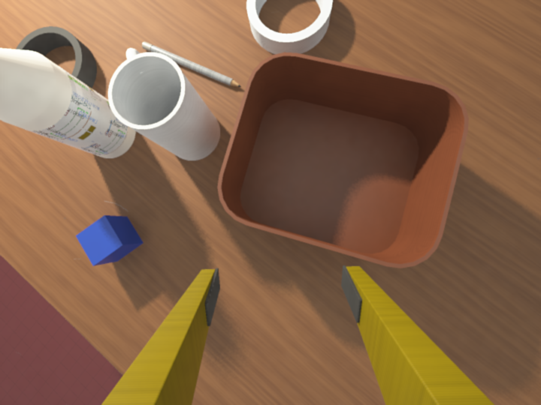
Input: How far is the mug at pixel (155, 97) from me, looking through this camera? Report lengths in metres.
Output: About 0.272 meters.
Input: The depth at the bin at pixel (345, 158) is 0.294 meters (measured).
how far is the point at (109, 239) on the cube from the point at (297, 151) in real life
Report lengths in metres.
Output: About 0.221 meters.
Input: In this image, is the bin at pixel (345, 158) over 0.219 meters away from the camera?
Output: Yes.
